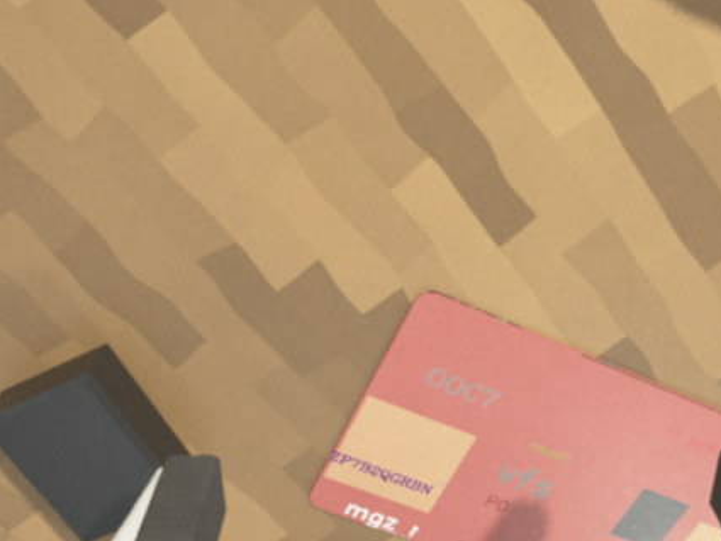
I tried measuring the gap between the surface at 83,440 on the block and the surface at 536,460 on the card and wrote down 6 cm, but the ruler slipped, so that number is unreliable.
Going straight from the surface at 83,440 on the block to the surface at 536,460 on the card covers 8 cm.
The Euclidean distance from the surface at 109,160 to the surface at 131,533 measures 6 cm.
